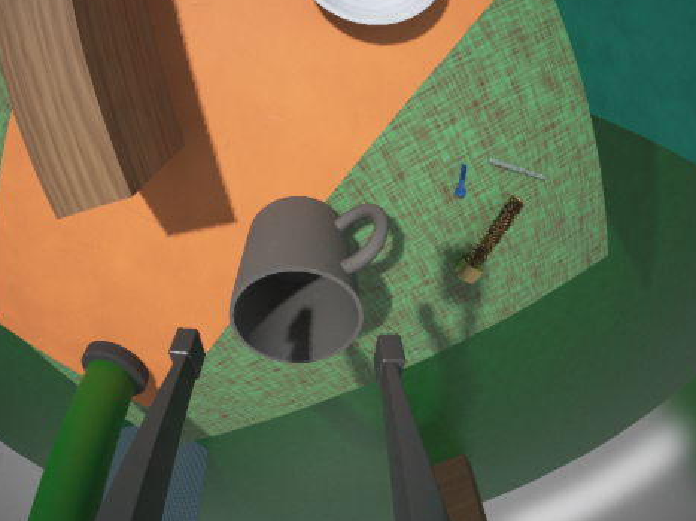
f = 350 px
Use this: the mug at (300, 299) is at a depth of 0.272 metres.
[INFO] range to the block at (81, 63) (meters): 0.107
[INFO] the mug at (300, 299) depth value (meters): 0.272
